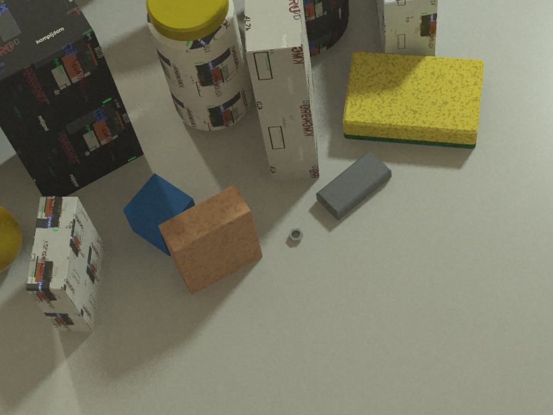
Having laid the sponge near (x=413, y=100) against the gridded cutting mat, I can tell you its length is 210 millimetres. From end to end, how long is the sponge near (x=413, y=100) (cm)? 21 centimetres.
